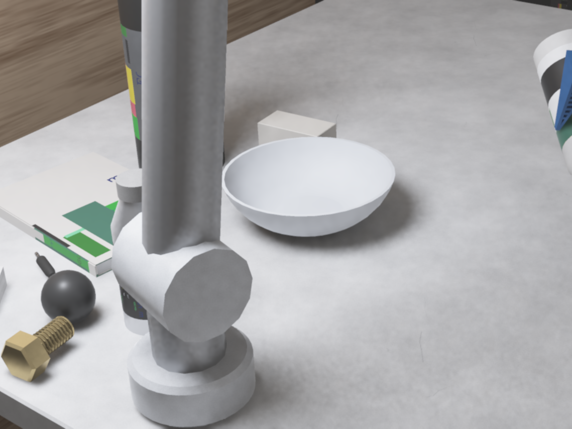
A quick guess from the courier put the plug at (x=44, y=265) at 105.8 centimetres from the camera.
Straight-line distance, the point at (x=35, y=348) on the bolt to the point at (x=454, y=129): 53.9 centimetres.
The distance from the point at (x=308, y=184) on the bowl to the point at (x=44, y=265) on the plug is 26.2 centimetres.
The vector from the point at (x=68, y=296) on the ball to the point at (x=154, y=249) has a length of 16.2 centimetres.
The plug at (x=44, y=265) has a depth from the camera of 92 centimetres.
